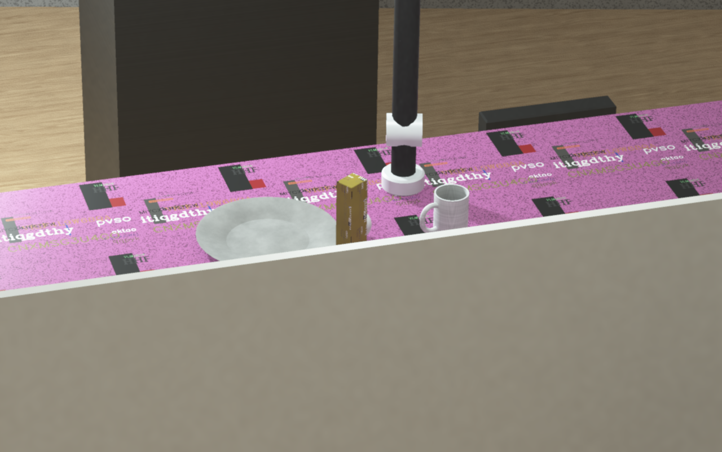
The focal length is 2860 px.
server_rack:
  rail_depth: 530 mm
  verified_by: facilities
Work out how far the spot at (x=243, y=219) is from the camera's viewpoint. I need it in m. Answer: 5.38 metres
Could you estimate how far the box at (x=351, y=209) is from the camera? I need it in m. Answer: 5.16 metres
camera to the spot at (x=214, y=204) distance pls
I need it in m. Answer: 5.44 metres
